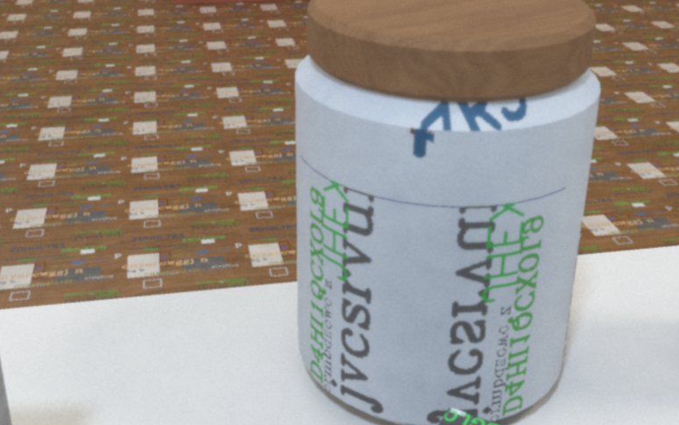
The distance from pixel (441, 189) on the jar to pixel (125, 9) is 120.5in.
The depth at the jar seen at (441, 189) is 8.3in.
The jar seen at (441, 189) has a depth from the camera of 8.3in.
